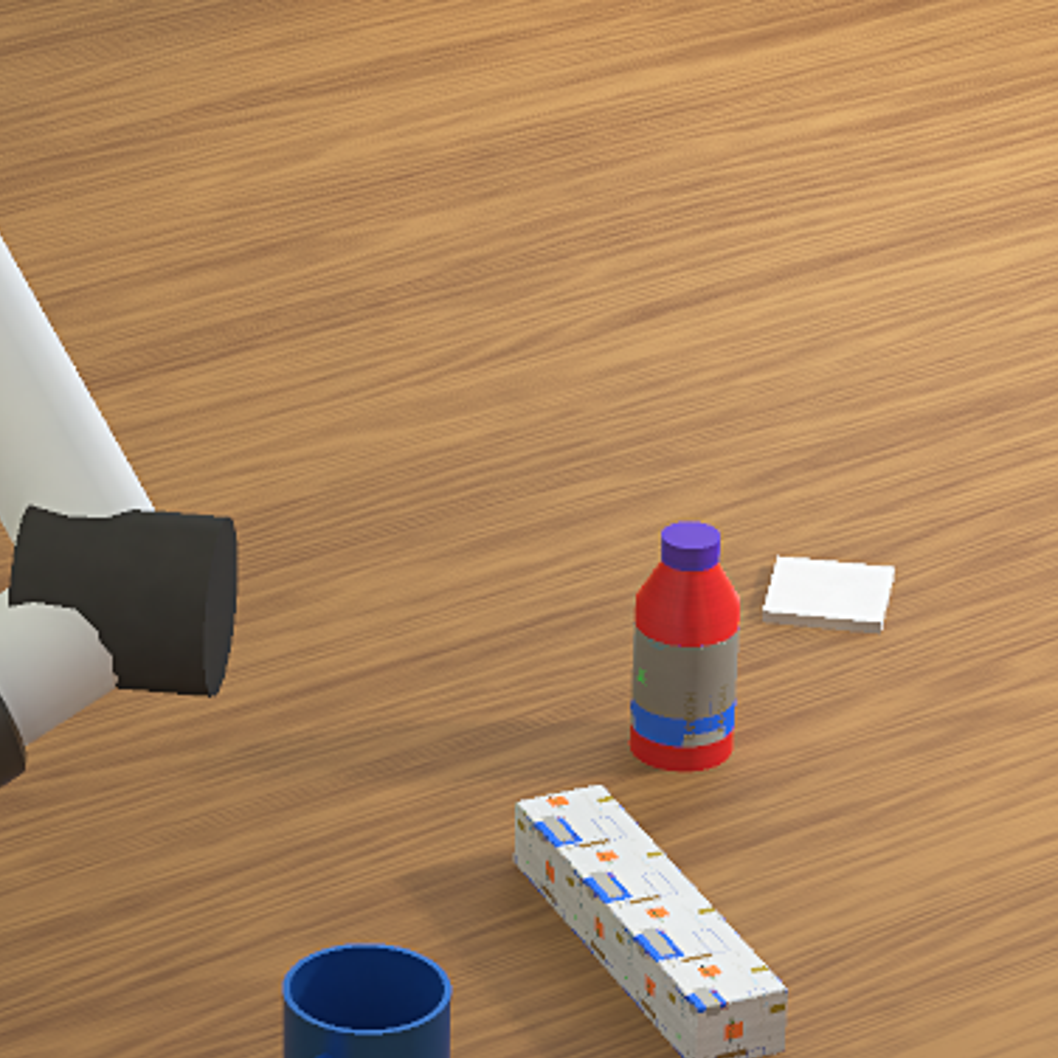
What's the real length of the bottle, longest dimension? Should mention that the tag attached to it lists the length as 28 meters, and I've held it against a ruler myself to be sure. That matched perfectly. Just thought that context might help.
I think there's been a mix-up: it looks like 0.13 meters, not 28 meters.
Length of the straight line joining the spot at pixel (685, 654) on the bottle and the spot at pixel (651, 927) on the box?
0.21 meters
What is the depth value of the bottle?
2.78 meters
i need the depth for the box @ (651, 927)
2.62 meters
